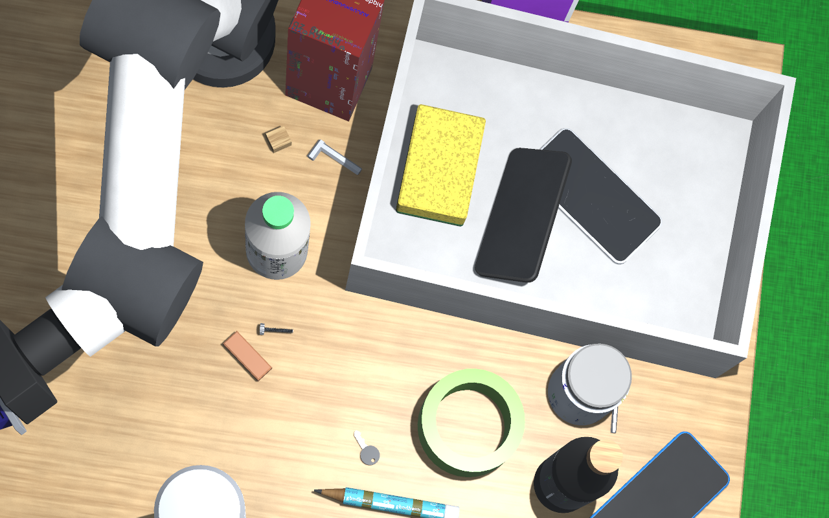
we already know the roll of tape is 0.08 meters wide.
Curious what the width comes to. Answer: 0.08 meters.
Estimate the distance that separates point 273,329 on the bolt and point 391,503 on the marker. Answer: 0.16 meters.
